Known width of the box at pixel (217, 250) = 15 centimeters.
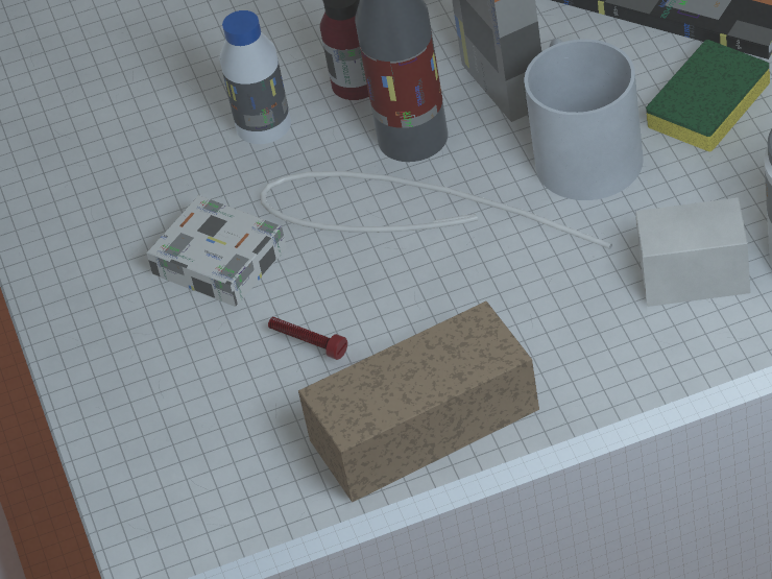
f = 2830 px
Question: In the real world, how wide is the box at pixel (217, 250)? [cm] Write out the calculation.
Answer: True size = 15.0 cm (as stated)
There's nothing to calculate: the width is 15.0 cm.
